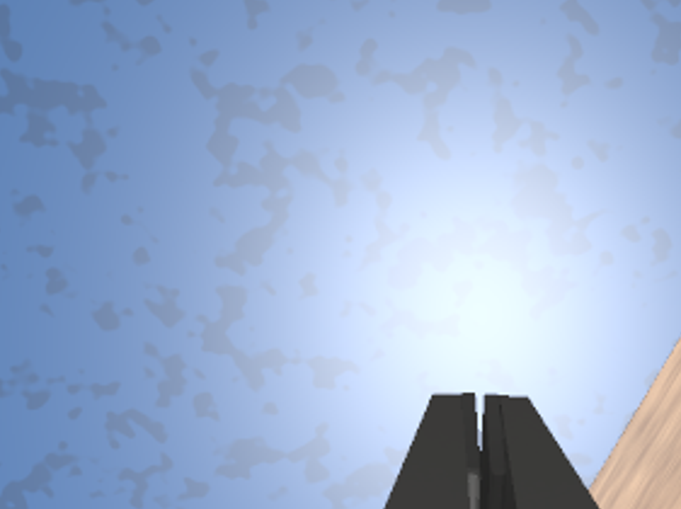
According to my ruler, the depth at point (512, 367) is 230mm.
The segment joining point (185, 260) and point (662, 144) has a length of 86mm.
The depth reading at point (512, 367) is 230mm.
